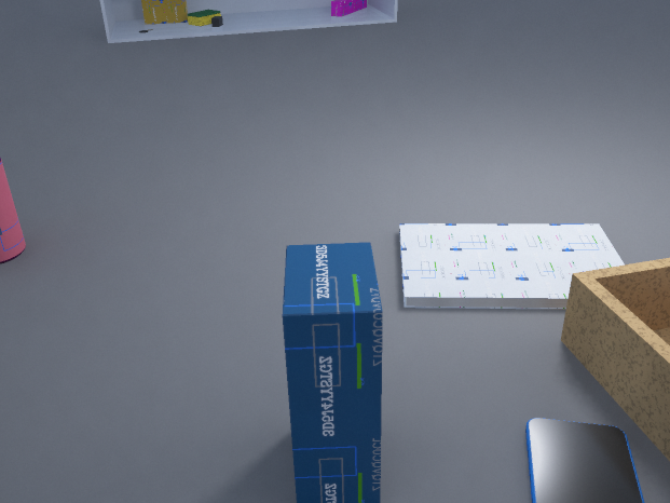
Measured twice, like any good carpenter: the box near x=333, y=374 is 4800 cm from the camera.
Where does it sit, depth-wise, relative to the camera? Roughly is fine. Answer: 4800 cm can't be right. It looks like about 42 cm.
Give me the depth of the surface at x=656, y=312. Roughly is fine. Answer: Estimated at 63 cm.
